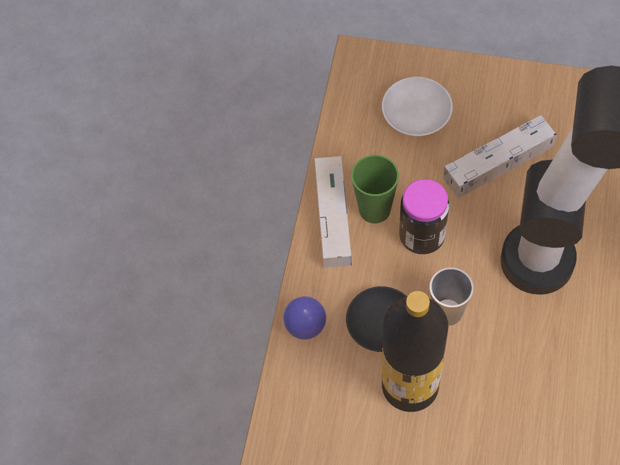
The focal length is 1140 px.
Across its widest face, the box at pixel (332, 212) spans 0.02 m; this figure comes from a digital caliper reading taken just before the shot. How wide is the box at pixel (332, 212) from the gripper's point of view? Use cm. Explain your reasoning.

Real size = 2.0 cm (from the question)
No estimate is needed, so the answer is 2.0 cm.
